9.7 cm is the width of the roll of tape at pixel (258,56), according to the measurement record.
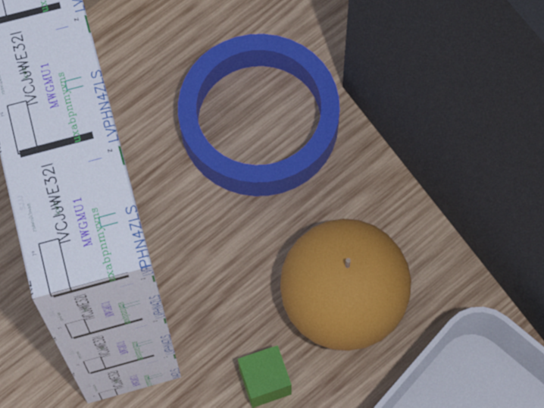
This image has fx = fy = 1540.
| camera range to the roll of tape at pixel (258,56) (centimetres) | 95.8 |
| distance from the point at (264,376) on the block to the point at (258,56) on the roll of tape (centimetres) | 20.3 |
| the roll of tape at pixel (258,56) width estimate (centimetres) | 9.7 |
